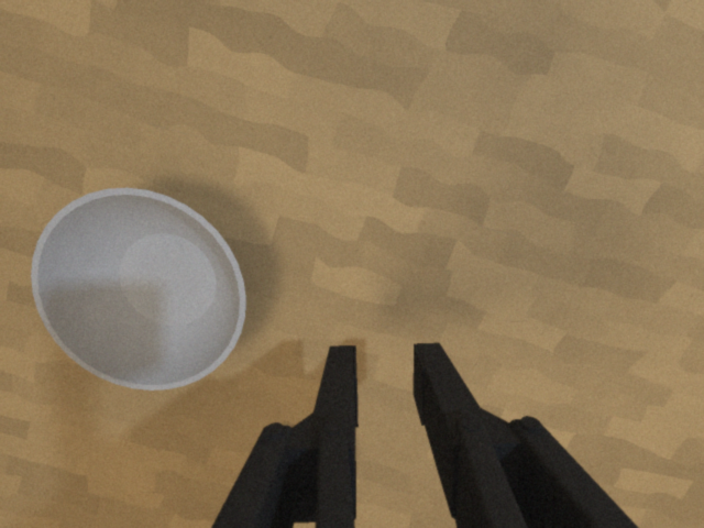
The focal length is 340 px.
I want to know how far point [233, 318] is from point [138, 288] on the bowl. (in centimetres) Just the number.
6.1
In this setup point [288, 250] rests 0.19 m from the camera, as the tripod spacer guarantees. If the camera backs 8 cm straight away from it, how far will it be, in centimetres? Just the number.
27
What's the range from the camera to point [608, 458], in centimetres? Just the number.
22.2
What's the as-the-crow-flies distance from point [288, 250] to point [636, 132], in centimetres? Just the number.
19.1
